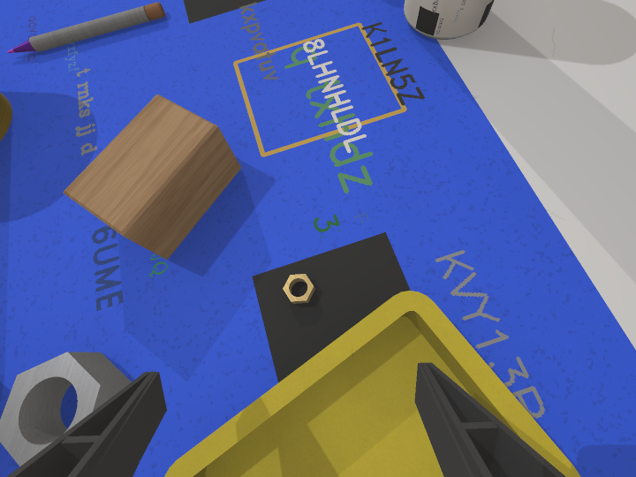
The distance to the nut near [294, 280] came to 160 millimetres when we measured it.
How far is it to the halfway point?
80 millimetres.
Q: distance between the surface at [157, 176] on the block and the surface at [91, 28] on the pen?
Approximately 177 millimetres.
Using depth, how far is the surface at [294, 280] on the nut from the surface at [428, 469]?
Approximately 96 millimetres.
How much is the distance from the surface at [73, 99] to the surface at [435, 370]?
Approximately 274 millimetres.
